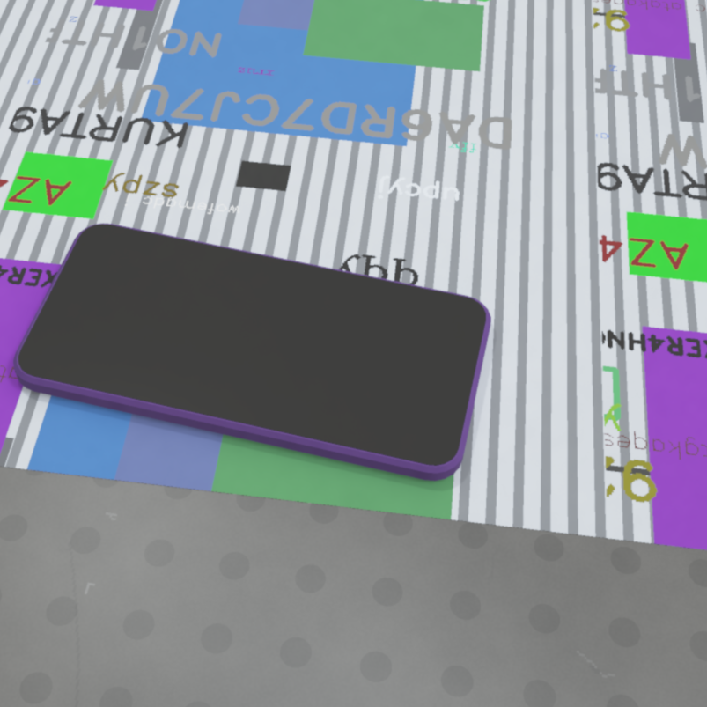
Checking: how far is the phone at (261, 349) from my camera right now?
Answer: 401 mm.
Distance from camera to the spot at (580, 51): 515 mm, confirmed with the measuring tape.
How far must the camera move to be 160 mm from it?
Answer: 355 mm.
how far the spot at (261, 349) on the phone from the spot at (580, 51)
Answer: 222 mm.
